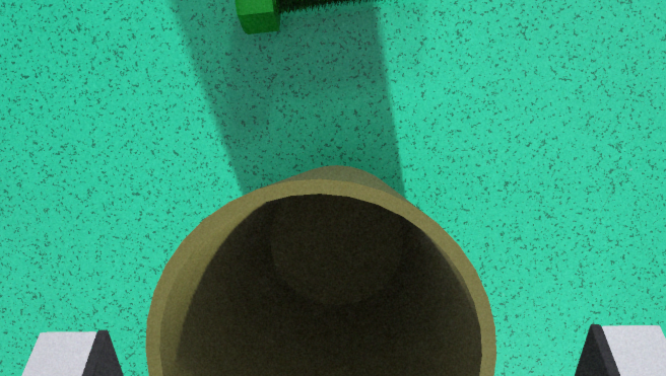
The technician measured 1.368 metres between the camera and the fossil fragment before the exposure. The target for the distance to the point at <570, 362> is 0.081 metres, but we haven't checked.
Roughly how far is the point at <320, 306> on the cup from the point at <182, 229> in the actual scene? approx 0.055 metres
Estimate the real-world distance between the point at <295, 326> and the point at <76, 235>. I'd say 0.087 metres.
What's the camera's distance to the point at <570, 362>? The point at <570, 362> sits about 0.243 metres away.
